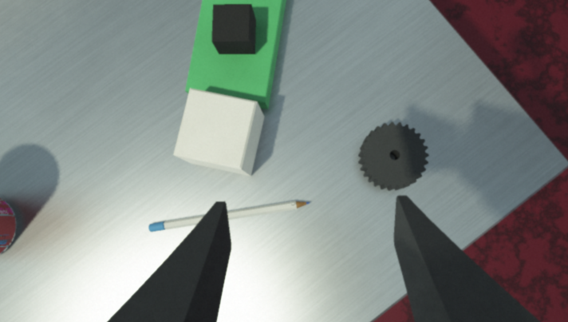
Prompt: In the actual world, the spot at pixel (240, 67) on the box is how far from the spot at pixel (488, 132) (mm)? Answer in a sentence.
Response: A string stretched from the spot at pixel (240, 67) on the box to the spot at pixel (488, 132) would measure 212 millimeters.

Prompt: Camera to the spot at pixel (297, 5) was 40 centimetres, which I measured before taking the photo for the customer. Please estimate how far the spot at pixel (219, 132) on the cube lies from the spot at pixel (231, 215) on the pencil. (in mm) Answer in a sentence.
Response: Taking depth into account, the spot at pixel (219, 132) on the cube and the spot at pixel (231, 215) on the pencil are 75 millimeters apart.

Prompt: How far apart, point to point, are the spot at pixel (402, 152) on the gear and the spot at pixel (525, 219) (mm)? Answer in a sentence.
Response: The vector from the spot at pixel (402, 152) on the gear to the spot at pixel (525, 219) has a length of 797 millimeters.

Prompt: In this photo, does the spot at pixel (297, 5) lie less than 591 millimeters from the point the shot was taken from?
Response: Yep

